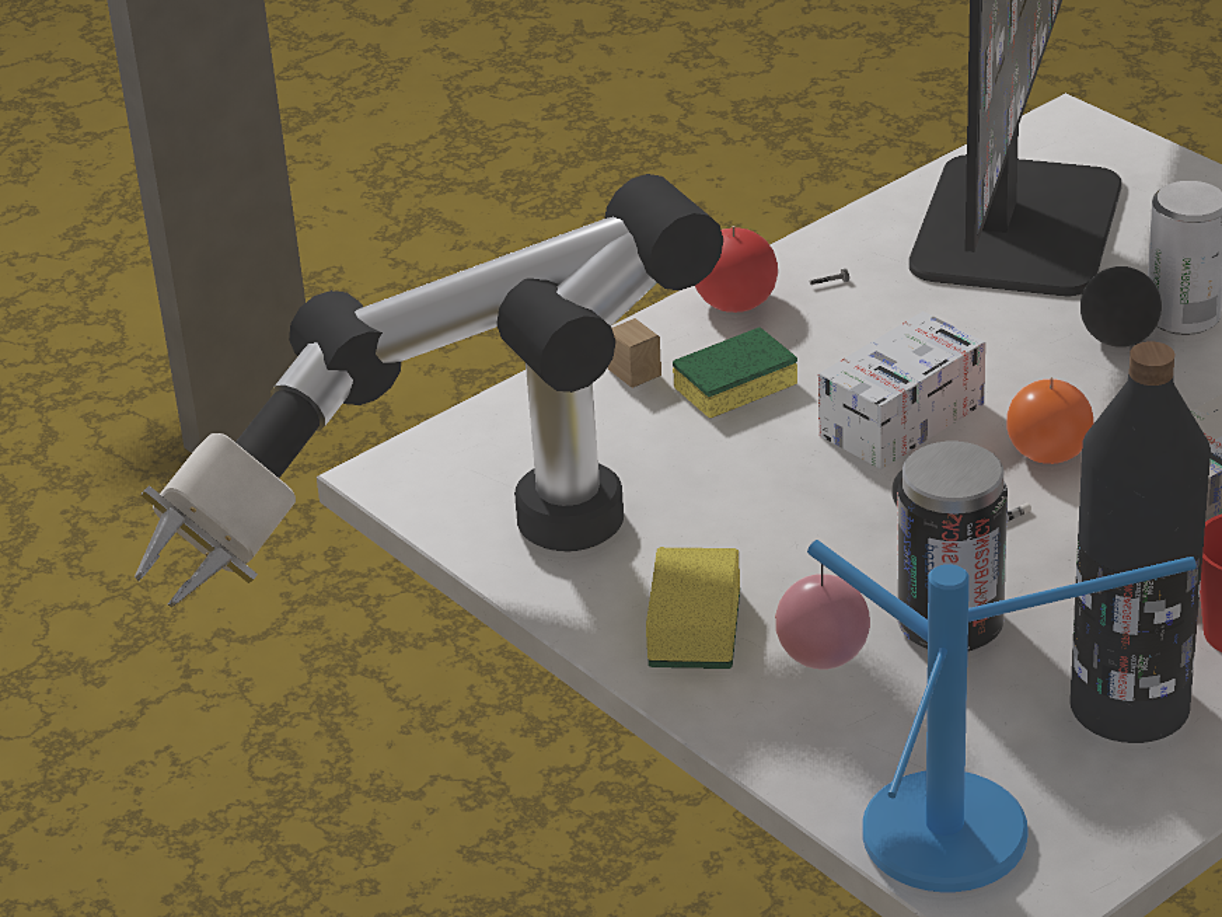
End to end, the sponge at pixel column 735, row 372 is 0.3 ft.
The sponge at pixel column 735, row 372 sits 7.3 ft from the camera.
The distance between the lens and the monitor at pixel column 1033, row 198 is 8.1 ft.
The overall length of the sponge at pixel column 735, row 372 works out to 0.3 ft.
